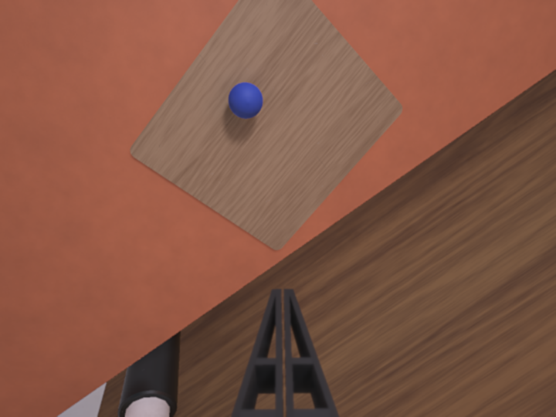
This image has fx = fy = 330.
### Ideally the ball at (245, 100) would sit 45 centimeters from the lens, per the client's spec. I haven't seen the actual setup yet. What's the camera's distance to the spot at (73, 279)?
44 centimeters

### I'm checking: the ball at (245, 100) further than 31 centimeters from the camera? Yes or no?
yes

